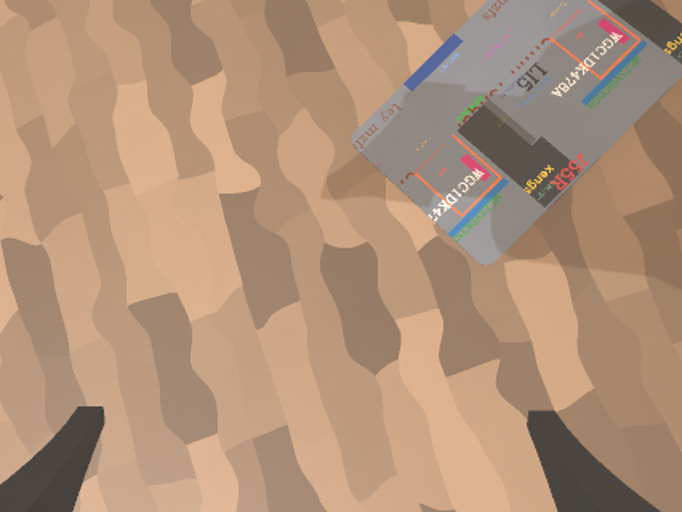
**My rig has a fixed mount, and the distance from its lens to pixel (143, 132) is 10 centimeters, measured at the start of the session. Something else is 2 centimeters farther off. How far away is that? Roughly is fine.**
That would be 12 centimeters.

